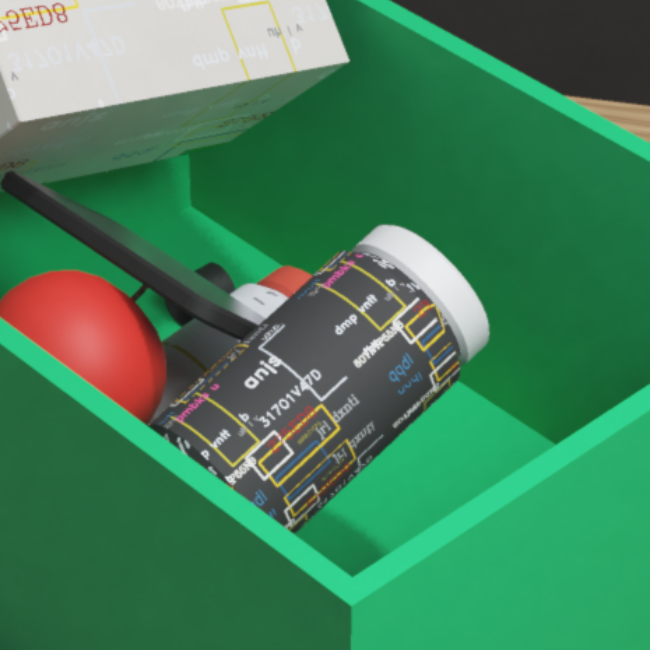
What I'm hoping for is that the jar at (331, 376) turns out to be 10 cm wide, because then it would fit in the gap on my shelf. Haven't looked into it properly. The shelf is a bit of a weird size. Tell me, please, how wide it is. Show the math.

Depth ~ 99.5 cm
Endpoints: (272, 315), (391, 442)
Span in pixels = sqrt((391 - 272)**2 + (442 - 315)**2) = 174 px
Focal length ~ 2760 px
Physical span = depth * span in pixels / focal length = 99.5 * 174 / 2760 = 6.3 cm
